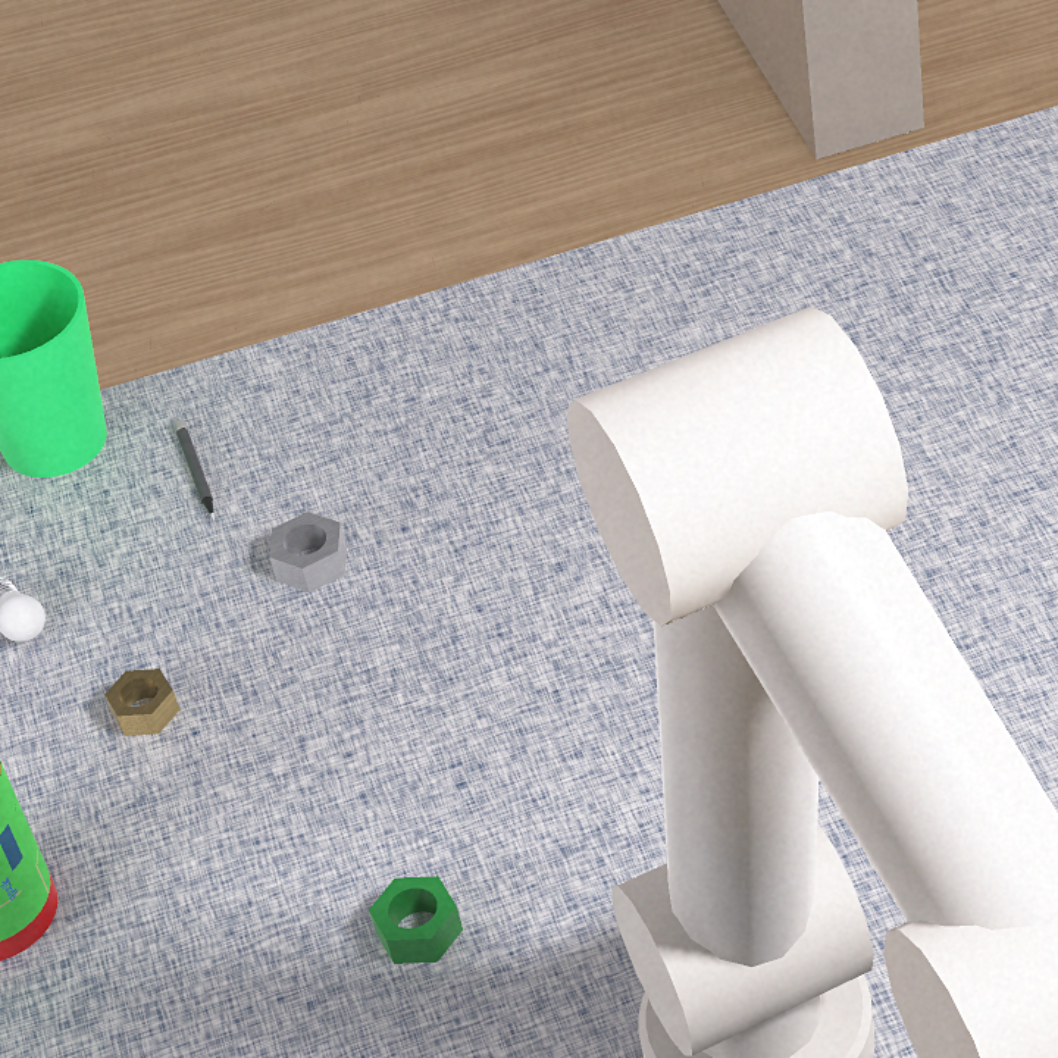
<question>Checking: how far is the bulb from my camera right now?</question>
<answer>It's 5.2 feet away.</answer>
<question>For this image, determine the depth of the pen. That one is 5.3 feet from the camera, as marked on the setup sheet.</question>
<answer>Using the given value, 5.3 feet.</answer>
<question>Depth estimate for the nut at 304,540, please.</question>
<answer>That's 5.2 feet.</answer>
